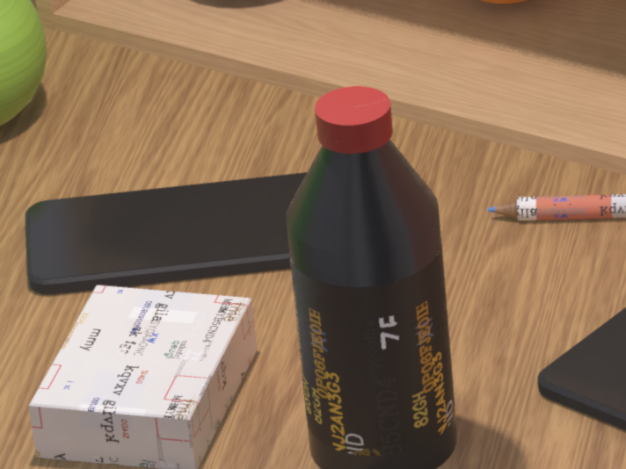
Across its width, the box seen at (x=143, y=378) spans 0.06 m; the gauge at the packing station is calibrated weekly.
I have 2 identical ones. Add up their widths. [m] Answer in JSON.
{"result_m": 0.12}
